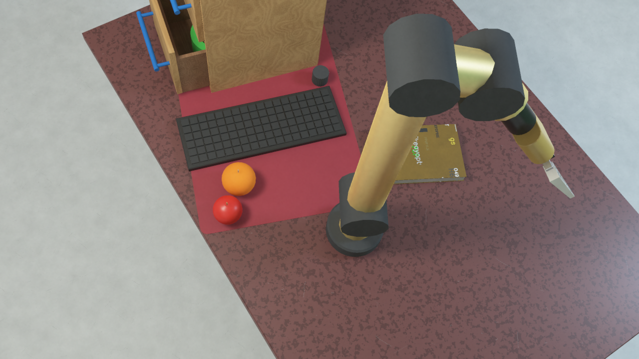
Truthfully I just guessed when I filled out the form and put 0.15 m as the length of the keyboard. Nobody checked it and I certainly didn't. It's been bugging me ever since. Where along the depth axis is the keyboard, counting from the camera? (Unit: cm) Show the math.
True span ≈ 35.5 cm
Edges: (182, 145), (337, 109)
Span in pixels = √((337 − 182)² + (145 − 109)²) = 159 px
Focal length ≈ 660 px
Distance from the camera = focal length × true span / span in pixels = 660 × 35.5 / 159 = 147.4 cm
